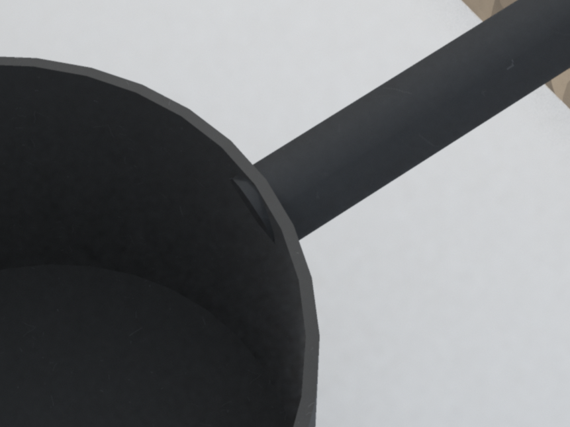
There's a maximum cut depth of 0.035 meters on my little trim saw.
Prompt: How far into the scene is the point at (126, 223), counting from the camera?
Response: 0.331 meters

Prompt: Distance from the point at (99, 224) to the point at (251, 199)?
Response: 0.091 meters

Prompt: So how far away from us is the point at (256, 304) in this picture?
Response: 0.308 meters

